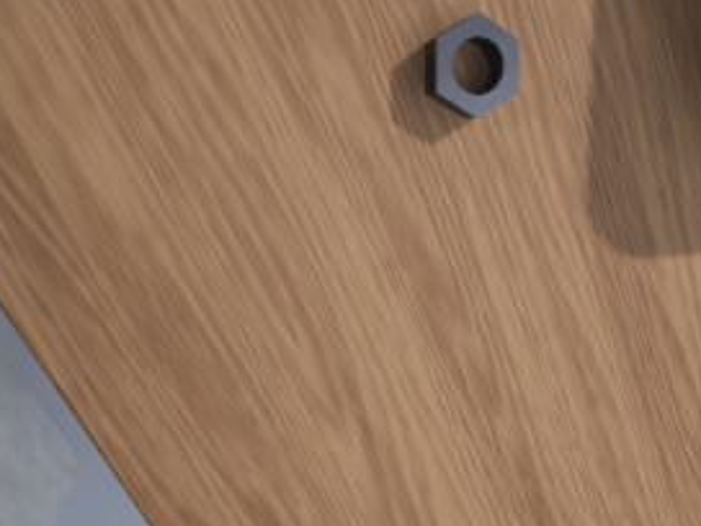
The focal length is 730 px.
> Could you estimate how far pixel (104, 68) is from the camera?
220mm
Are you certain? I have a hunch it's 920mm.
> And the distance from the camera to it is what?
220mm
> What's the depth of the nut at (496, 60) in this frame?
229mm
